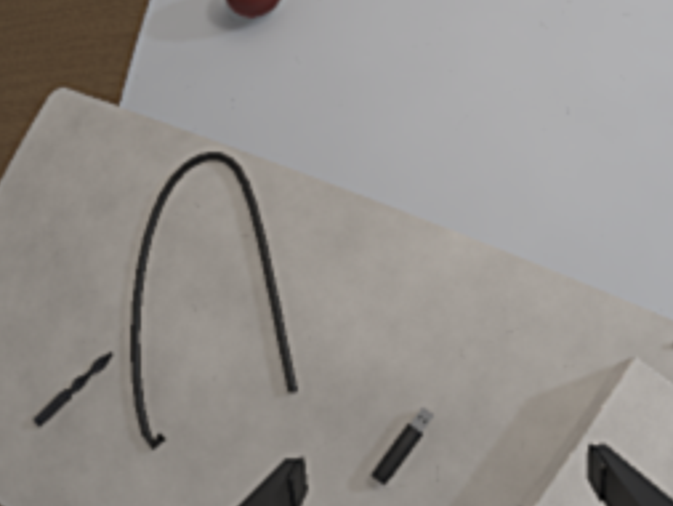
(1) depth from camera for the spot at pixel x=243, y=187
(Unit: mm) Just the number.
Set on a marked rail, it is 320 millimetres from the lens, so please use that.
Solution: 320
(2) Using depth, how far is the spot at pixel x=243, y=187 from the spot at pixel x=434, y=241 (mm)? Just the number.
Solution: 103
